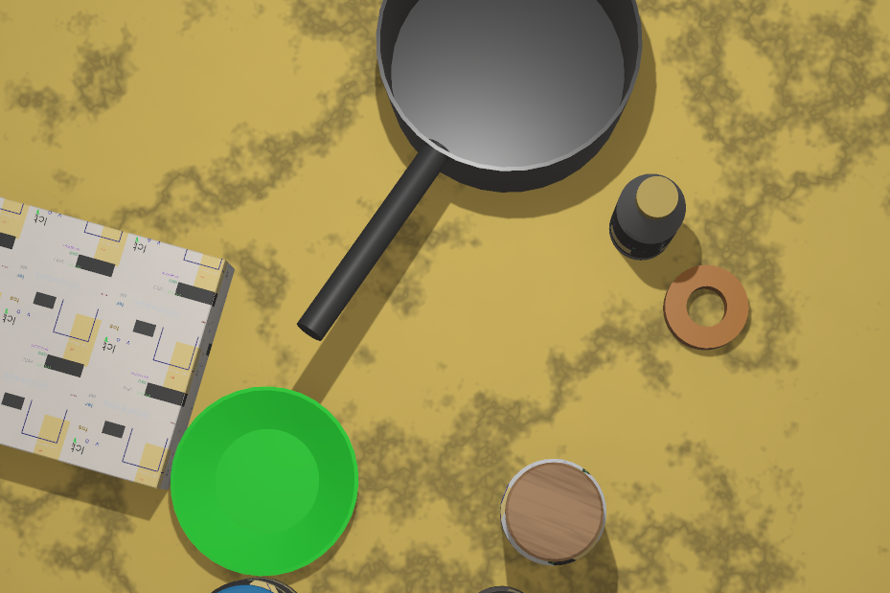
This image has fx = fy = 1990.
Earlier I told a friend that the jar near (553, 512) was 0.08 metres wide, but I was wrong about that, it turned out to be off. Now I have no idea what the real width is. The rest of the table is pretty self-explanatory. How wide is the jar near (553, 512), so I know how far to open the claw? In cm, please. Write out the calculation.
Distance from the camera: about 142.5 cm
Edge pixels: (500, 512), (605, 512)
Span in the image = 605 - 500 = 105 px
True span = distance from the camera * span in the image / focal length = 142.5 * 105 / 1990 = 7.5 cm
